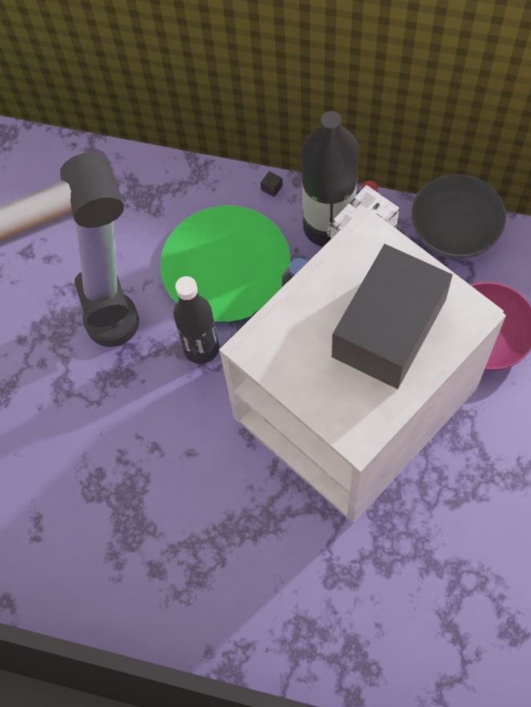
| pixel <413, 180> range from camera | 234 centimeters |
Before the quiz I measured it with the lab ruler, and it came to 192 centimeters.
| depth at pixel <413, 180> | 192 centimeters |
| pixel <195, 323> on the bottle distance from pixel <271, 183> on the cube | 30 centimeters |
